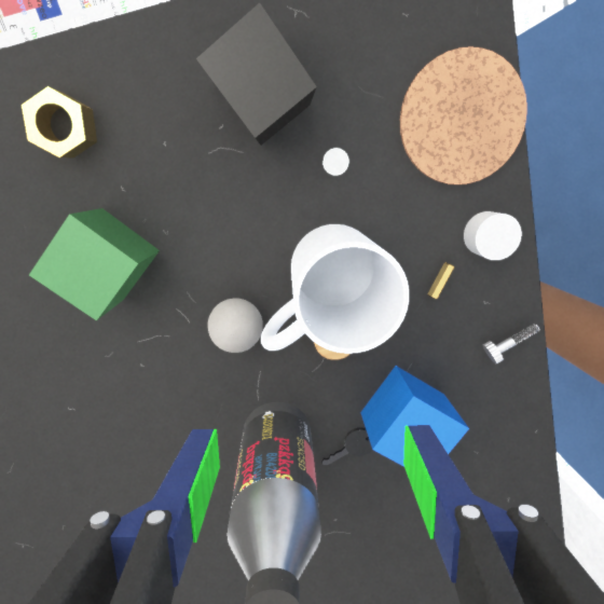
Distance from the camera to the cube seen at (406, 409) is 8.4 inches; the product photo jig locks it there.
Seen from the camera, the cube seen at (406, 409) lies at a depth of 8.4 inches.
